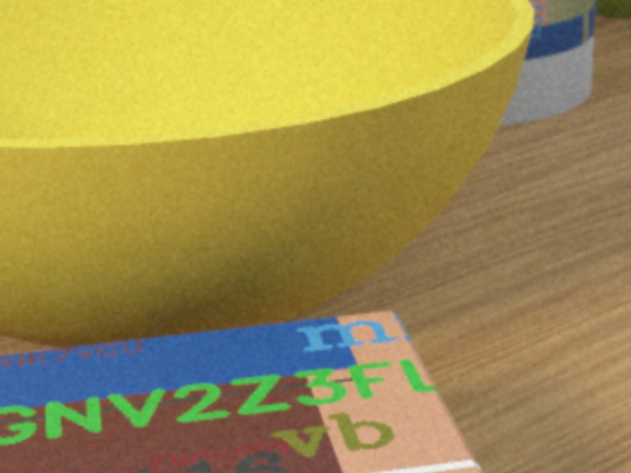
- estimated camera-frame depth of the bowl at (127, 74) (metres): 0.3
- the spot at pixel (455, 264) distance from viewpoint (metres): 0.26
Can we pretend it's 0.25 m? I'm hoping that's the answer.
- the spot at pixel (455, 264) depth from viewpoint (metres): 0.26
